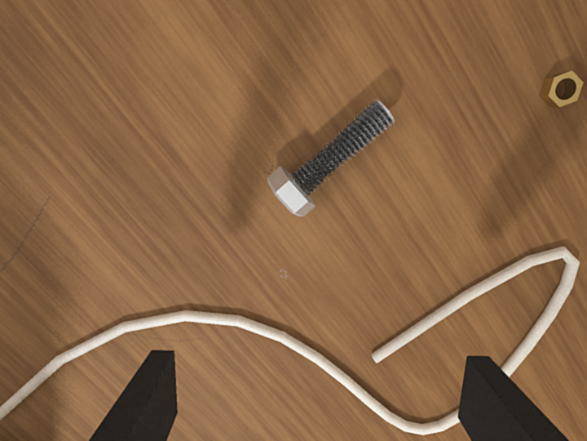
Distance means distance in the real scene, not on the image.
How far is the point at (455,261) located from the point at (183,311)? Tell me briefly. roughly 10.5 cm
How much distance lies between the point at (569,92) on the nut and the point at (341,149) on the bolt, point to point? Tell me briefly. Approximately 7.7 cm.
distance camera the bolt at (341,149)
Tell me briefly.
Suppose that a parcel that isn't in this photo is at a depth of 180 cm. Depth: 11.8 cm.
